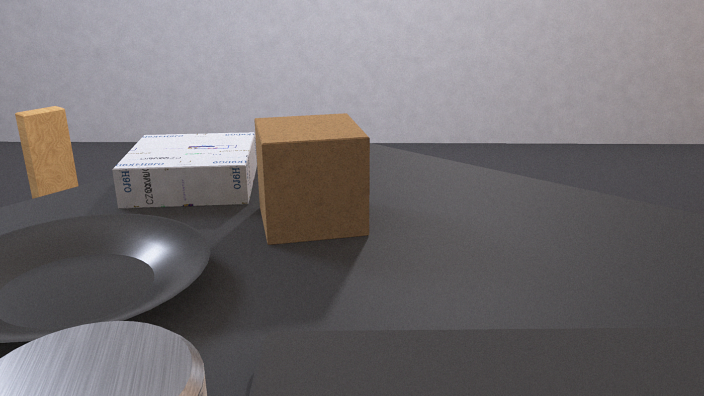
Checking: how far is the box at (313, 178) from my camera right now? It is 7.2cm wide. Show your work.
Physical span ≈ 7.2 cm (your figure)
Edges: (258, 181), (369, 174)
Apparent span = sqrt((369 - 258)^2 + (181 - 174)^2) = 111 px
Focal length ≈ 610 px
Depth = focal length * physical span / apparent span = 610 * 7.2 / 111 = 39.6 cm
